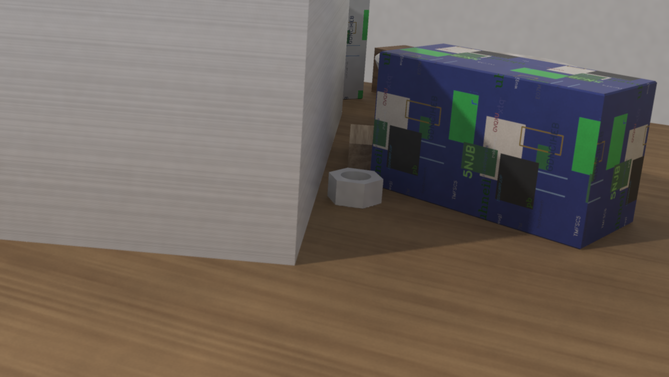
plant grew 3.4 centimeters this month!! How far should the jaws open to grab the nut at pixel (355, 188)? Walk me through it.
Depth ≈ 47.4 cm
Edge pixels: (328, 186), (382, 190)
Span in pixels = √((382 − 328)² + (190 − 186)²) = 54 px
Focal length ≈ 900 px
Physical span = depth × span in pixels ÷ focal length = 47.4 × 54 ÷ 900 = 2.8 cm
